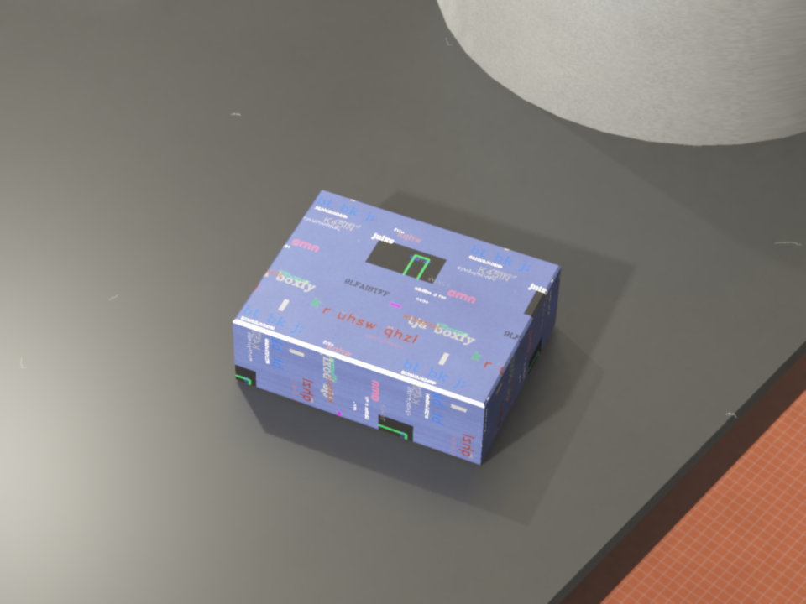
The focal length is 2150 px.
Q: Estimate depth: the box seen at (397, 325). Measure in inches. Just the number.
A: 26.8
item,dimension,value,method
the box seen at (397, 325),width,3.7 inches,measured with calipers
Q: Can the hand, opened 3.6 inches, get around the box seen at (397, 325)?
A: no
